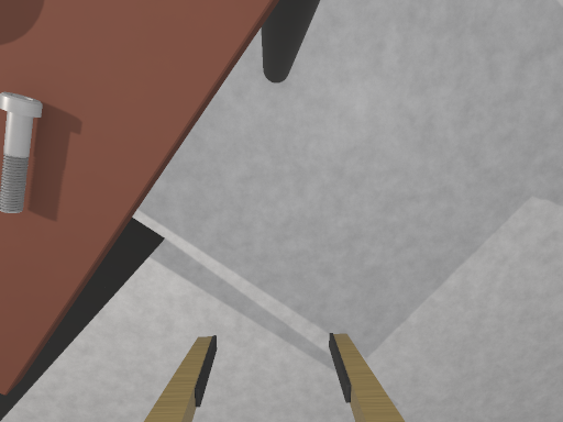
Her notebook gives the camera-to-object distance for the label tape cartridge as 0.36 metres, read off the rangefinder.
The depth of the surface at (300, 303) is 1.229 metres.
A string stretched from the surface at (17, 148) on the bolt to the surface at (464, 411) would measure 2.011 metres.
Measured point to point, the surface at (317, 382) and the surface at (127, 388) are 0.884 metres apart.
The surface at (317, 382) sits 1.358 metres from the camera.
